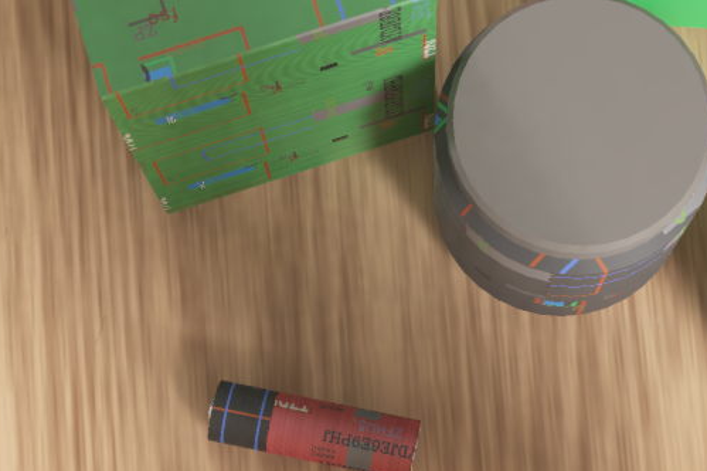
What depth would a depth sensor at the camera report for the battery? Around 79 centimeters.
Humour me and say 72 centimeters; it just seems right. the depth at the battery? Roughly 79 centimeters.
